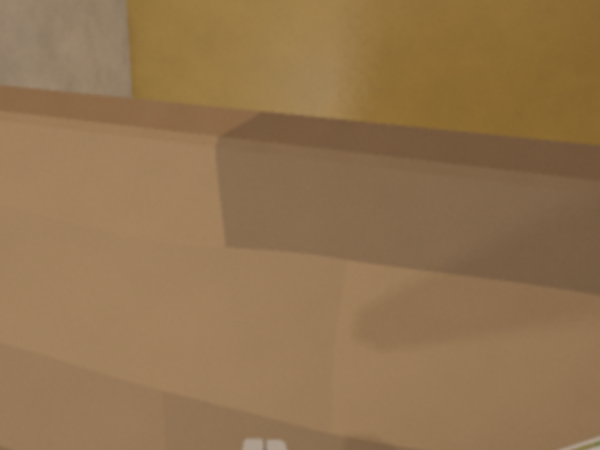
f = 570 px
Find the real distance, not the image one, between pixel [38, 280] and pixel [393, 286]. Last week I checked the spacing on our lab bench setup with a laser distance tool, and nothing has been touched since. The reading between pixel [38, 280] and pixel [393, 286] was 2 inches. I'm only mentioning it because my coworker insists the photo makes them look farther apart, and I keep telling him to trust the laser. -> I get 2 inches.
